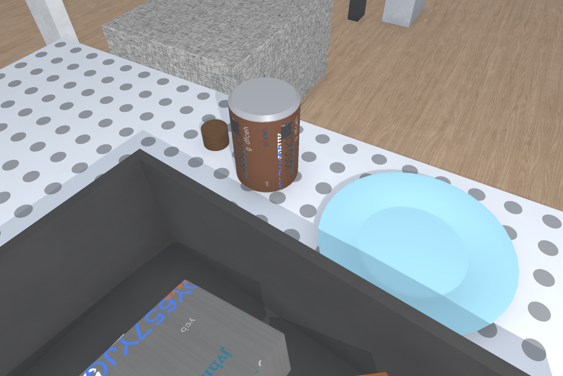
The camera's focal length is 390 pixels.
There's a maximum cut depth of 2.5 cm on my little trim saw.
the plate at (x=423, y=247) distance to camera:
39.9 cm.
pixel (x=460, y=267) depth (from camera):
38.3 cm.
